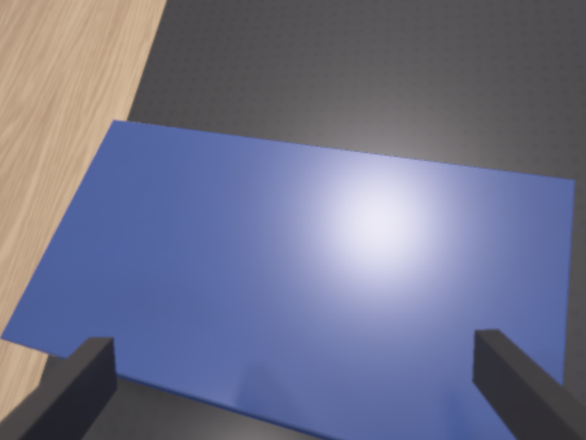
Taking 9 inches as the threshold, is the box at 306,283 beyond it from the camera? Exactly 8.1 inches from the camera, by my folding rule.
No.

